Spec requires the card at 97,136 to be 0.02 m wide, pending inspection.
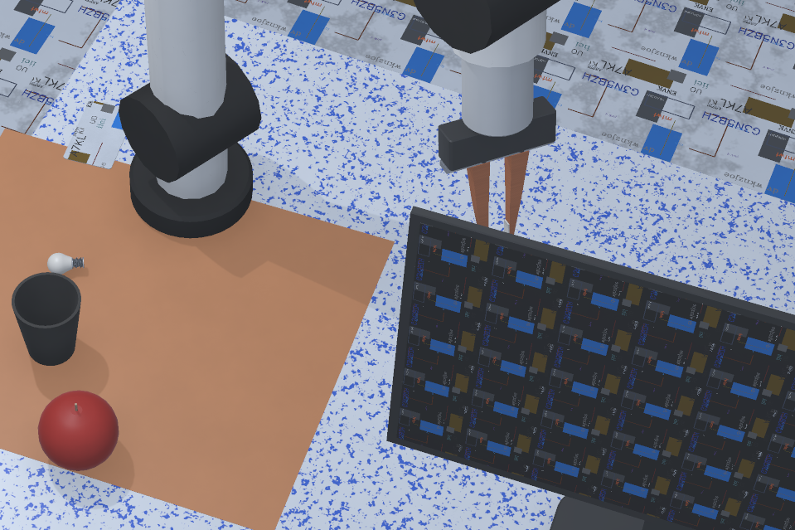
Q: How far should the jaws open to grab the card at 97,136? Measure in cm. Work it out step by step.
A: Distance from the camera ≈ 241.3 cm
Endpoints: (77, 126), (120, 145)
Size in pixels = sqrt((120 - 77)^2 + (145 - 126)^2) = 47 px
Focal length ≈ 2250 px
Actual size = distance from the camera * size in pixels / focal length = 241.3 * 47 / 2250 = 5.0 cm
